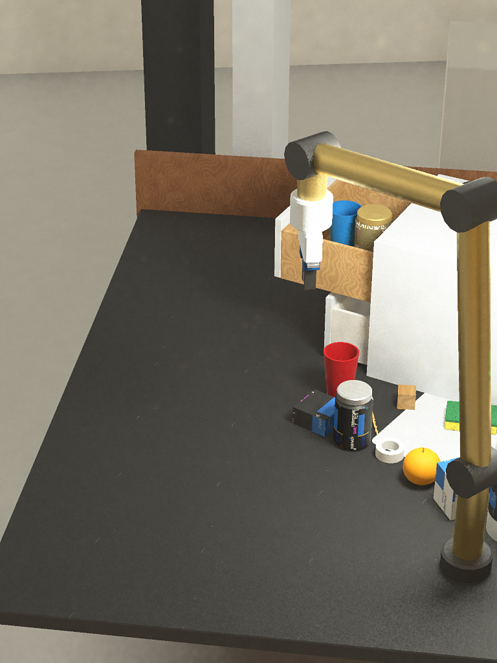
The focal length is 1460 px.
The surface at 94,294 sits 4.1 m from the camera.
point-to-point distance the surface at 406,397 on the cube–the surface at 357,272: 0.24 m
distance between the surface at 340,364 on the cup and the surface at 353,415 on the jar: 0.14 m
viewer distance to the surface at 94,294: 4.1 m
